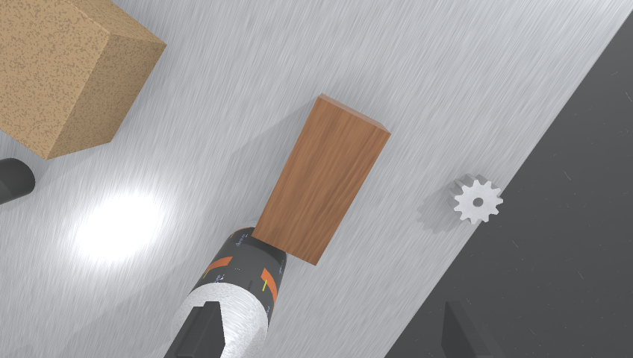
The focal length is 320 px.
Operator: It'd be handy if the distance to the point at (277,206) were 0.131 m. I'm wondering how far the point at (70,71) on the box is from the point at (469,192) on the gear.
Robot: 0.311 m.
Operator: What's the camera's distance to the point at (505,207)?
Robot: 0.983 m.
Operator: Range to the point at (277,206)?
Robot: 0.252 m.
